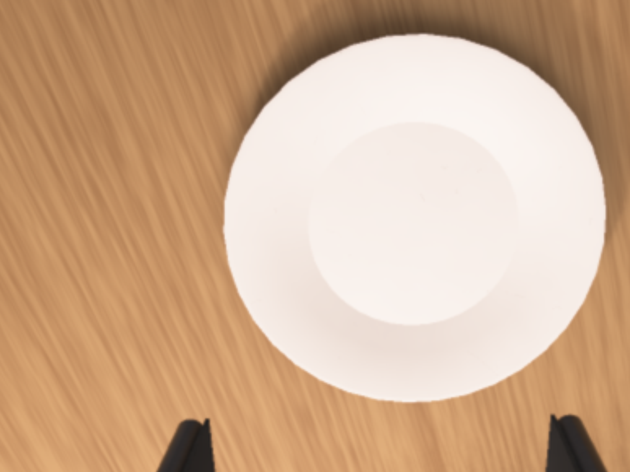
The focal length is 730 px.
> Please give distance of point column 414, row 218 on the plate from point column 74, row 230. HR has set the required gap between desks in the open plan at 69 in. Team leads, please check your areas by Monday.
8.3 in.
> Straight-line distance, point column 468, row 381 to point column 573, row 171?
5.8 in.
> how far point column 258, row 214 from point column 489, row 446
9.1 in.
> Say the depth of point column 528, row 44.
16.3 in.
